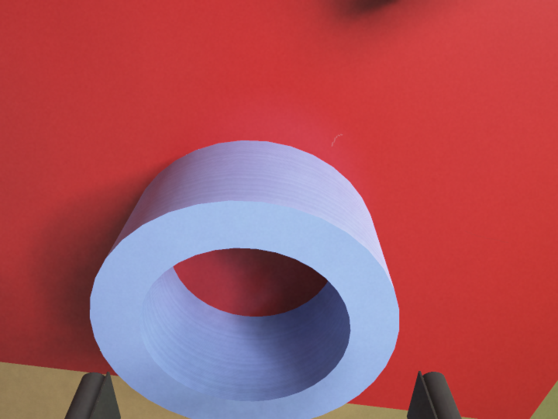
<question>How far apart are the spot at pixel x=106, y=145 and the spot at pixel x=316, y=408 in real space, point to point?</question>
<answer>Around 13.6 centimetres, point to point.</answer>
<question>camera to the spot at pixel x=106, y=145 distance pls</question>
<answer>I'd say 17.7 centimetres.</answer>
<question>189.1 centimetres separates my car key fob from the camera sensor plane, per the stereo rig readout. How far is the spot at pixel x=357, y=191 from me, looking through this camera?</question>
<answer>About 18.7 centimetres from the camera.</answer>
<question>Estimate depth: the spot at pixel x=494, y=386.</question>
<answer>About 24.7 centimetres from the camera.</answer>
